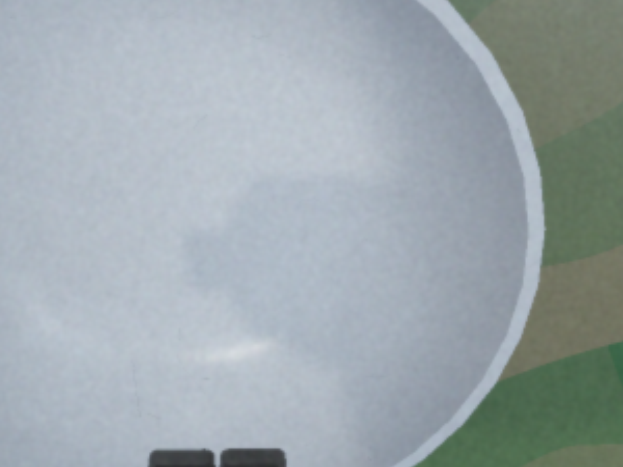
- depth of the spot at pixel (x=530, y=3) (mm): 190
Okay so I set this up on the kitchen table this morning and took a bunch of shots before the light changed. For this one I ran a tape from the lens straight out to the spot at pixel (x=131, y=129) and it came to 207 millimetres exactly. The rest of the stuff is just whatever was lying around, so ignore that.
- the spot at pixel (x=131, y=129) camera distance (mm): 207
